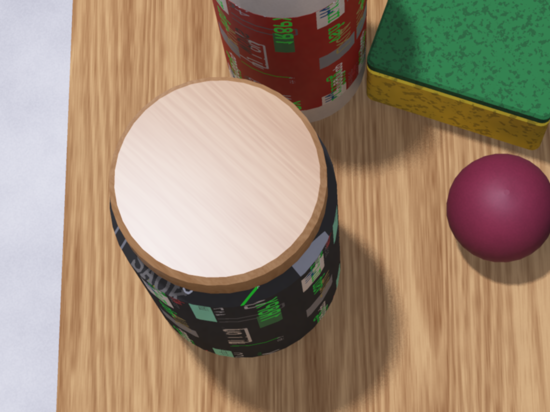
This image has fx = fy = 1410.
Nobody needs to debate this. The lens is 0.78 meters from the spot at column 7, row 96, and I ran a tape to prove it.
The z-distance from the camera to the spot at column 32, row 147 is 0.771 meters.
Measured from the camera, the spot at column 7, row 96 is 0.78 meters away.
